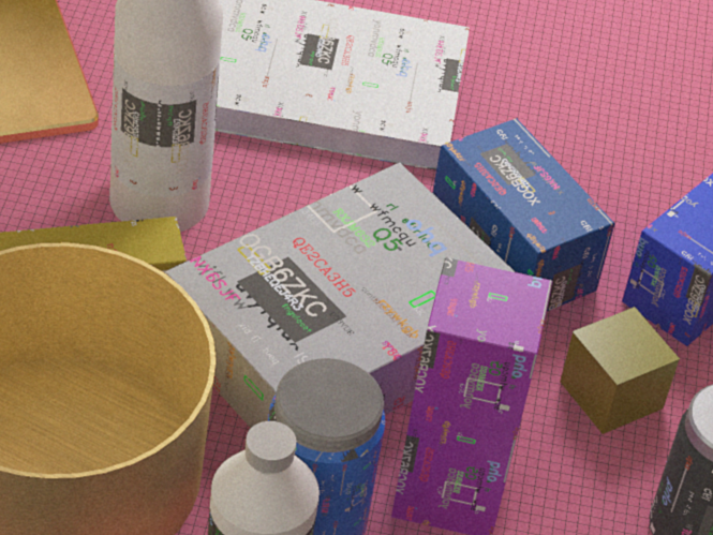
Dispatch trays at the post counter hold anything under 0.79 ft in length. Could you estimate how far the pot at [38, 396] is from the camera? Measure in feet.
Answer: ~4.9 ft
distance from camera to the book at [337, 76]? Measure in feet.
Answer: ~5.6 ft
